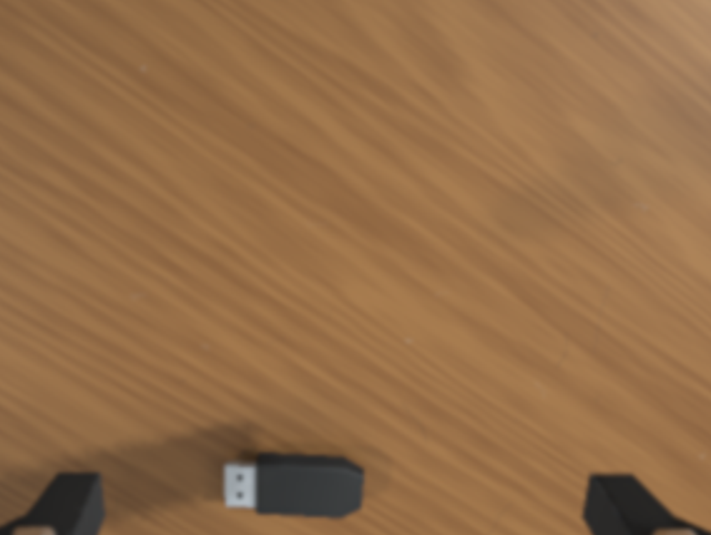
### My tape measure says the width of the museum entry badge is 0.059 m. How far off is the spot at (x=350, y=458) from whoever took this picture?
0.221 m

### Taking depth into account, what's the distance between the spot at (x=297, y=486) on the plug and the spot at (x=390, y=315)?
0.057 m

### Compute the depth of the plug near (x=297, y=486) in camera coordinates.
0.215 m

